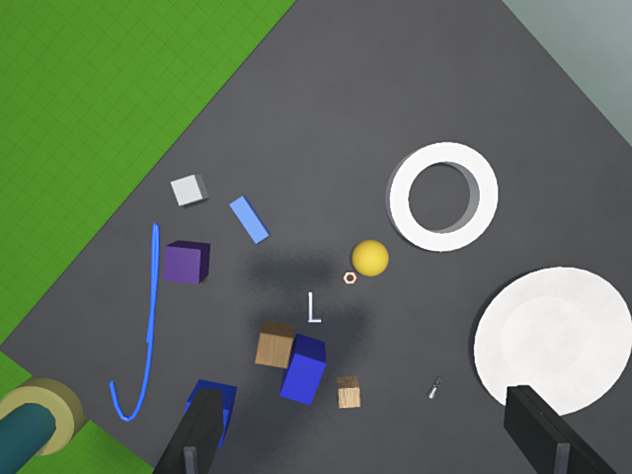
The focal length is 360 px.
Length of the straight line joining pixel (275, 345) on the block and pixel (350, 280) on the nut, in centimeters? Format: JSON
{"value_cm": 10.9}
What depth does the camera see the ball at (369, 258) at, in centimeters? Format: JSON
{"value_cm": 36.7}
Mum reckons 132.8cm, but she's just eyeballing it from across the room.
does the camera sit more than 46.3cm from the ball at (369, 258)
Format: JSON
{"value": false}
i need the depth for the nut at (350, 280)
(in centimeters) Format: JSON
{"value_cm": 40.7}
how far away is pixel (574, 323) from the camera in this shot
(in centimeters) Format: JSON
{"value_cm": 41.9}
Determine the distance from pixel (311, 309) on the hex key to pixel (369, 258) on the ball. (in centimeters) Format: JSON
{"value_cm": 9.8}
